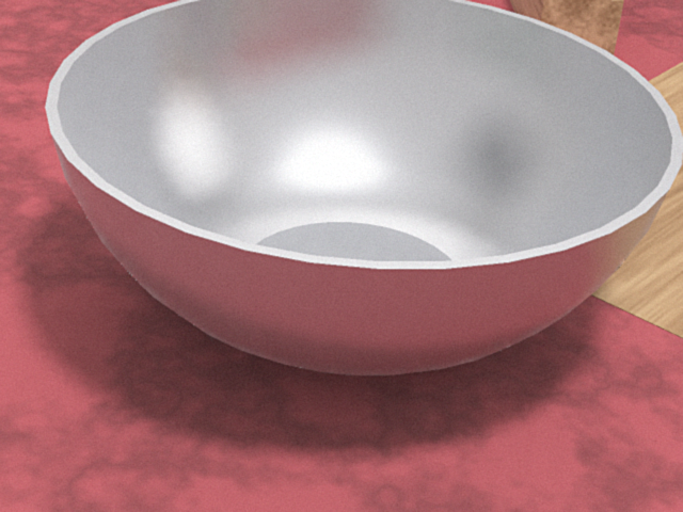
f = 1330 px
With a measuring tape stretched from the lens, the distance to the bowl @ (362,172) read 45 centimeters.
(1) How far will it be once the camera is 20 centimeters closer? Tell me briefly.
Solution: Going by the figure you gave, it's 25 centimeters.
